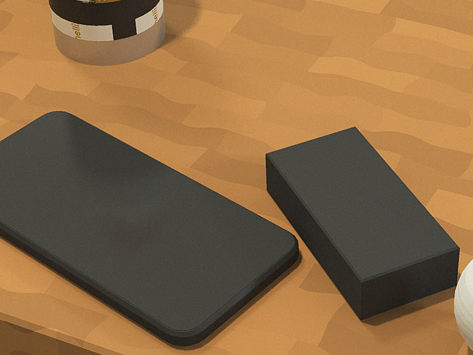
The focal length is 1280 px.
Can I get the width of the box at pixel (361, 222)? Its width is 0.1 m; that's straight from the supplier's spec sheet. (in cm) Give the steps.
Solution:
Physical span = 10.0 cm (as stated)
So the width is 10.0 cm.
